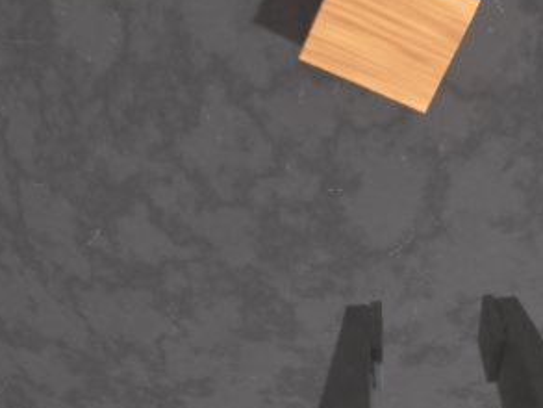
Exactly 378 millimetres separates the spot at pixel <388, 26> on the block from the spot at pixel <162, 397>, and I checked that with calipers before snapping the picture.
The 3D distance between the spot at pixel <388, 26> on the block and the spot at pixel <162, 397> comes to 378 millimetres.
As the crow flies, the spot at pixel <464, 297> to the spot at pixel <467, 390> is 108 millimetres.
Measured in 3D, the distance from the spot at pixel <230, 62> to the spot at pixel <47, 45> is 130 millimetres.
